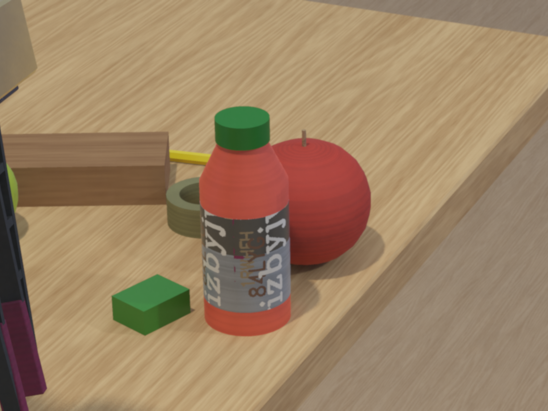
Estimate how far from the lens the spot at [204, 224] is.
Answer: It's 110.5 centimeters away.
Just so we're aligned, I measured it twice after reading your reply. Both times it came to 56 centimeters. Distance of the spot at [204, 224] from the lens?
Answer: The camera is 56 centimeters from the spot at [204, 224].
